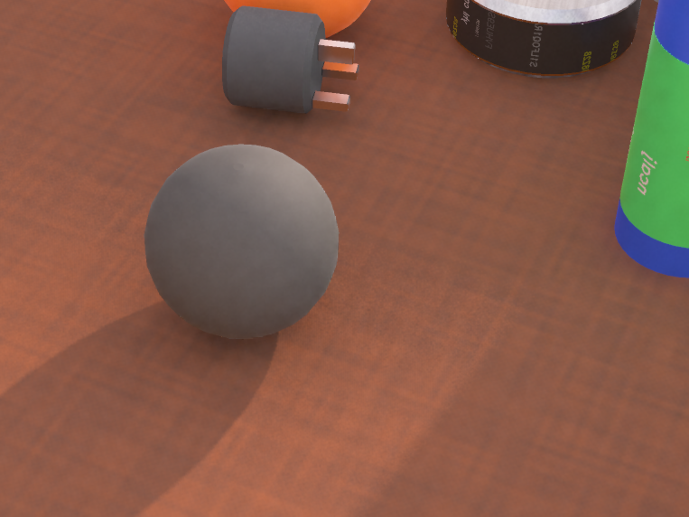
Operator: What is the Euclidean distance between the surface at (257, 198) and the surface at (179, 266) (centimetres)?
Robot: 3.4
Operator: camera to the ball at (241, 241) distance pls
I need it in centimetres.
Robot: 44.9
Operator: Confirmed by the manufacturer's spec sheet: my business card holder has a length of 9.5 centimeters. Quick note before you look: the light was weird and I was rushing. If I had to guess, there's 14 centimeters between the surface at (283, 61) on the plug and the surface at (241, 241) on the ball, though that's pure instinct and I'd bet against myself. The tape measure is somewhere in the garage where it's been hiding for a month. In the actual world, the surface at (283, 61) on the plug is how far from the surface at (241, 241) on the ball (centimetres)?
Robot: 13.4
